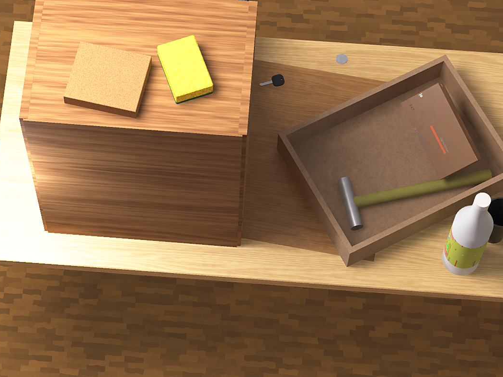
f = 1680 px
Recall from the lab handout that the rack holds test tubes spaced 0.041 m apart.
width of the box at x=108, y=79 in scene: 0.13 m.
